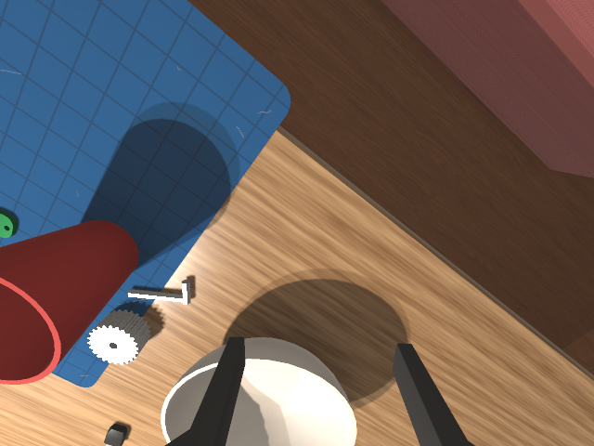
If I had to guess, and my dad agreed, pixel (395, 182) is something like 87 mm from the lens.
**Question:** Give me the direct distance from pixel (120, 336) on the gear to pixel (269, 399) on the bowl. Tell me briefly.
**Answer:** Estimated: 144 mm.

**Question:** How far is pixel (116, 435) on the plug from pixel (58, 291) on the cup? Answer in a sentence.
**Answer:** That's roughly 241 mm.

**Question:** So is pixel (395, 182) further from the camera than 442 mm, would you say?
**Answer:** yes

